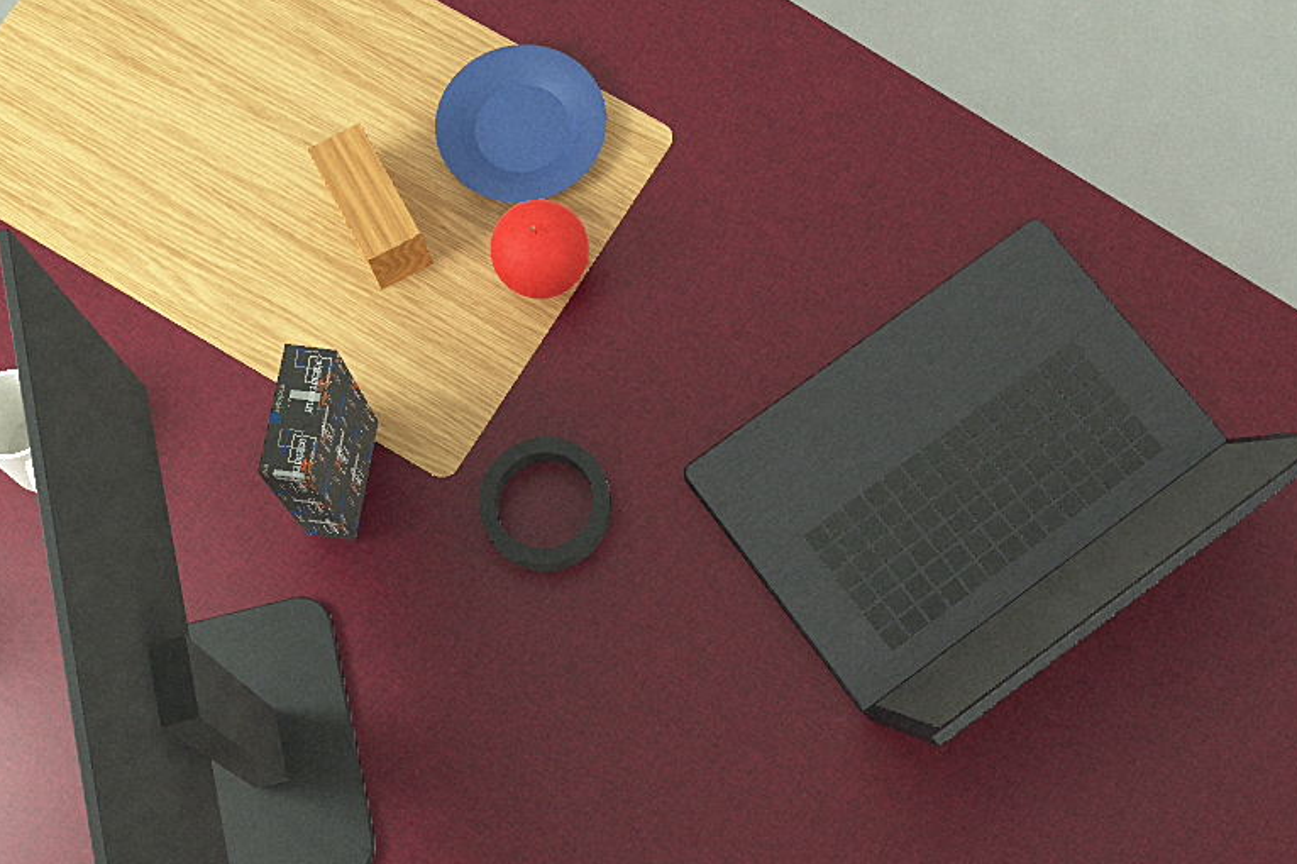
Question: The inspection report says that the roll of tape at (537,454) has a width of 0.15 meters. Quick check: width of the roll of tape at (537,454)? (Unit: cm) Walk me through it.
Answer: Actual span ≈ 15.0 cm (as stated)
No estimate is needed, so the answer is 15.0 cm.
